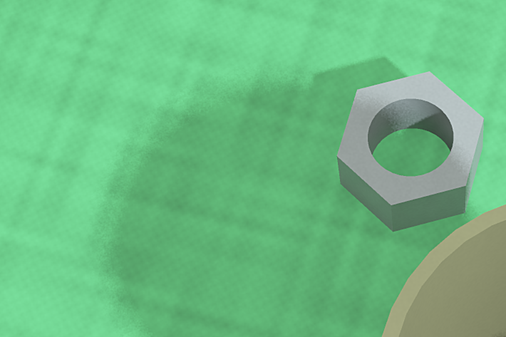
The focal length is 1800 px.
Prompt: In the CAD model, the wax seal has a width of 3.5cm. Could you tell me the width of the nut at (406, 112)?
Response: 3.6cm

